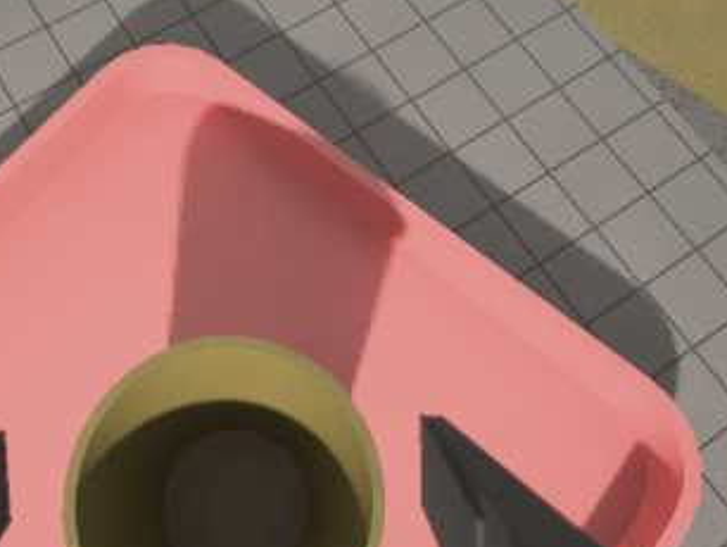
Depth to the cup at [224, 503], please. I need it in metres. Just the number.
0.273
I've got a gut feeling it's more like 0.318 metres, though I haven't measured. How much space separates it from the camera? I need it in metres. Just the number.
0.273
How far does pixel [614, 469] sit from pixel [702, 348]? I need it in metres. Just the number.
0.058
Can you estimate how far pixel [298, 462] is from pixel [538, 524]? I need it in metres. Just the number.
0.184
